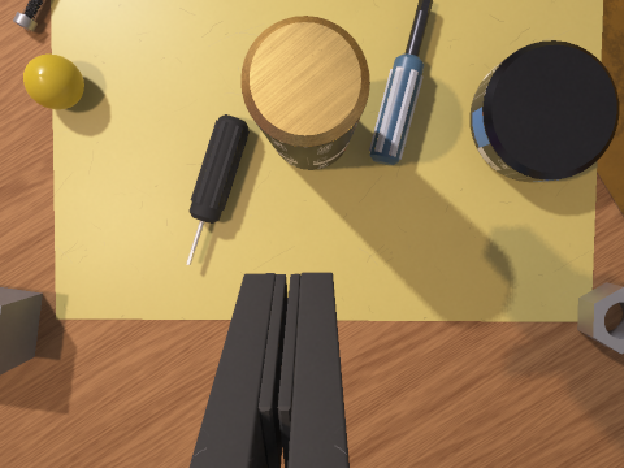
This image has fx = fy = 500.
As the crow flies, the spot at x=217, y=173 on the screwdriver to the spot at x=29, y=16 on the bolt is 157 mm.
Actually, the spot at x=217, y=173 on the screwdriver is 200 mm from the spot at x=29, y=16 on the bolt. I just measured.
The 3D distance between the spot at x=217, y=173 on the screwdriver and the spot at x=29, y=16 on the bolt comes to 200 mm.
